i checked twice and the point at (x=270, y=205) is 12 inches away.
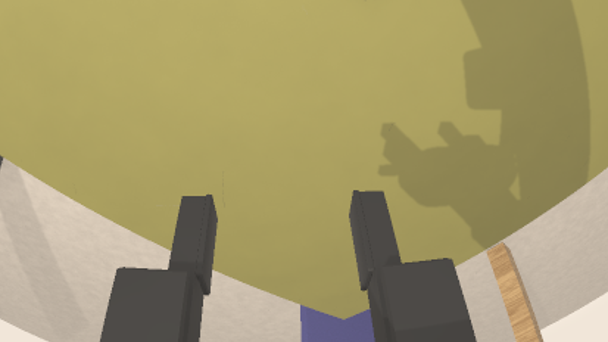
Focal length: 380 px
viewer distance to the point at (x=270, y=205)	12 inches.
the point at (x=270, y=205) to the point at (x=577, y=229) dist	82 inches.
